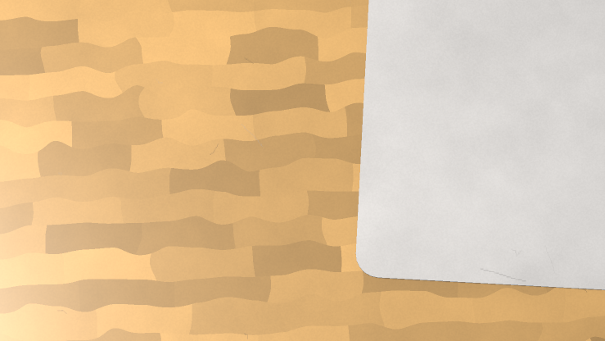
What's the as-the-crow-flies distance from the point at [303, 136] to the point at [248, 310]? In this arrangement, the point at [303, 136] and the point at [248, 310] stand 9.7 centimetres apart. 9.7 centimetres
